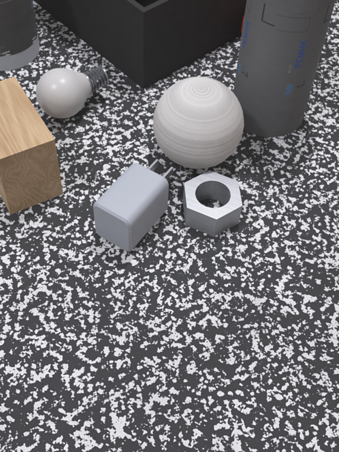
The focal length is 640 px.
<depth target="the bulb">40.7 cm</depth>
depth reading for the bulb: 40.7 cm
